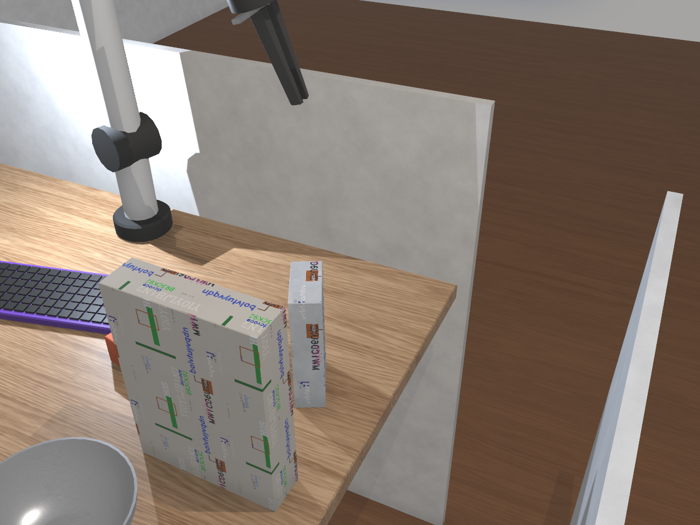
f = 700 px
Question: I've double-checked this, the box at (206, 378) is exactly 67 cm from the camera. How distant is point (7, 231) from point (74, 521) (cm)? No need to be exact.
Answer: 64

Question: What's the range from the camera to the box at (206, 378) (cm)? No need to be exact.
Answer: 67

